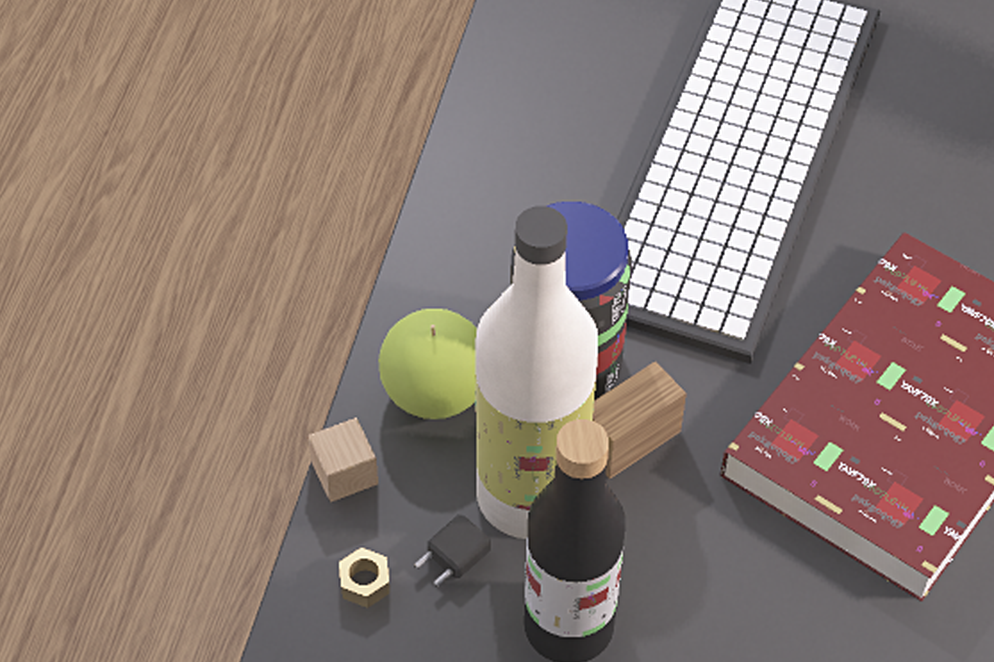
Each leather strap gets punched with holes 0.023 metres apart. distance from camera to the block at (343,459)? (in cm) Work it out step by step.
Actual size ≈ 3.9 cm
Endpoints: (316, 469), (370, 449)
Size in pixels = √((370 - 316)² + (469 - 449)²) = 58 px
Focal length ≈ 2110 px
Distance = focal length × actual size / size in pixels = 2110 × 3.9 / 58 = 141.9 cm
